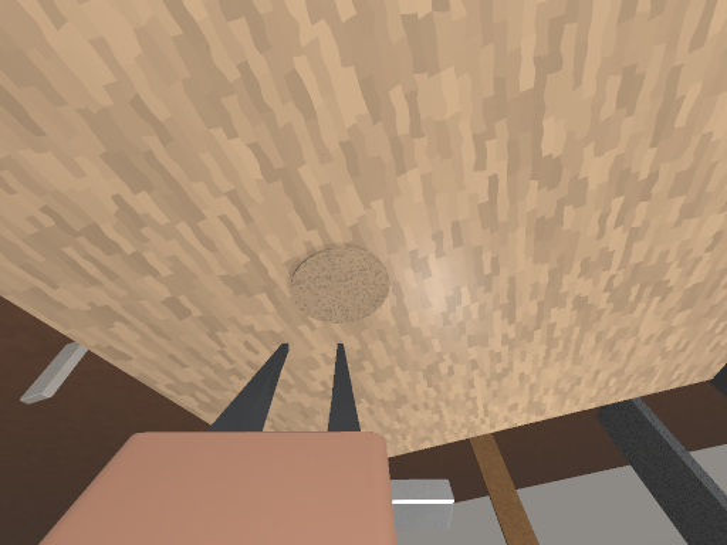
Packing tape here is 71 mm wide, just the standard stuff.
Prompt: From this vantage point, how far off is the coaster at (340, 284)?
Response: 272 mm.

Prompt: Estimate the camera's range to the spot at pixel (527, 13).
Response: 165 mm.

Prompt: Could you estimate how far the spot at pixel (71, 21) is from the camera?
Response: 148 mm.

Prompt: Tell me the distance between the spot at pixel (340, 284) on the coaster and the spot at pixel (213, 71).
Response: 178 mm.

